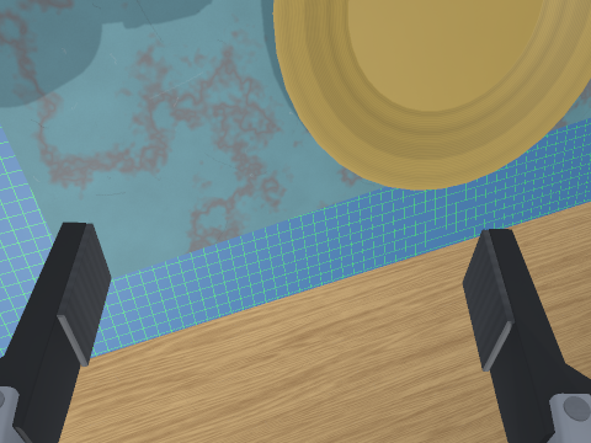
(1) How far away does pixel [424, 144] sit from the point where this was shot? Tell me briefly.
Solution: 431 mm from the camera.
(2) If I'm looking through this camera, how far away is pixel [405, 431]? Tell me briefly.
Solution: Somewhere near 1757 mm.
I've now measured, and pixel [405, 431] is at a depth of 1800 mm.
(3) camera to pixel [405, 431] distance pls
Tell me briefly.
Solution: Using the given value, 1800 mm.
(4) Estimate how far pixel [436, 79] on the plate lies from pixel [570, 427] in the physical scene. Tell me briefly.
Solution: I get 356 mm.
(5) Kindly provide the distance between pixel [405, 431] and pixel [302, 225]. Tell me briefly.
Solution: Straight line: 1525 mm.
